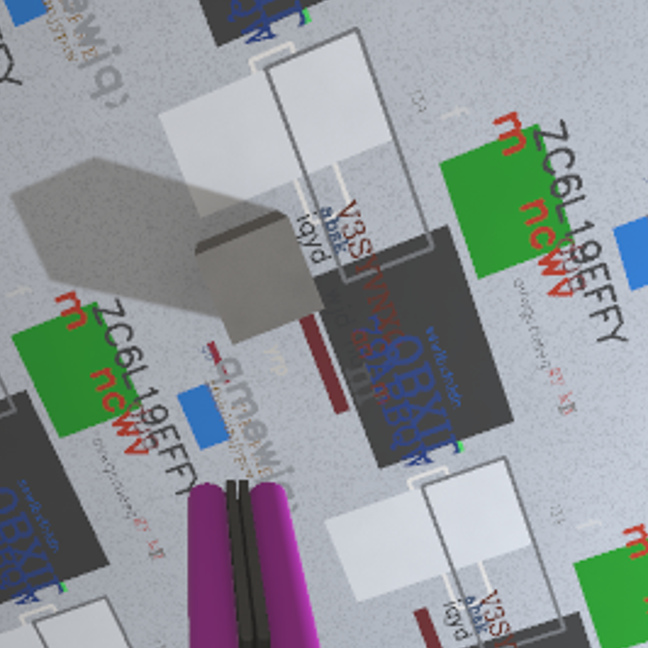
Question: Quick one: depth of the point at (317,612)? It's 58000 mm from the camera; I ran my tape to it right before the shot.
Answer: It looks closer to 341 mm, so I'd double-check that 58000 mm.

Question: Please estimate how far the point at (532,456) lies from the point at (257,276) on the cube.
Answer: ~182 mm.

